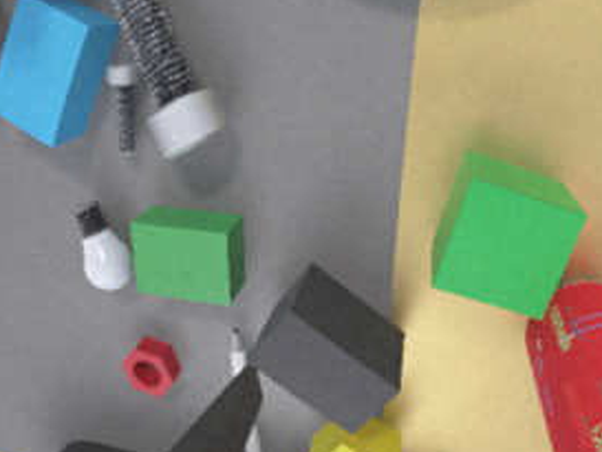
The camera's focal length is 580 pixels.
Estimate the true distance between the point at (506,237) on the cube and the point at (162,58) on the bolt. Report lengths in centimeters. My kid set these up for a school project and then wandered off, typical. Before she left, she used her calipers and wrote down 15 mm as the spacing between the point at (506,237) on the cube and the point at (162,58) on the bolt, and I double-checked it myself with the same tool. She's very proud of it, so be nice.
That 15 mm doesn't fit this picture. I'd estimate 15 cm.

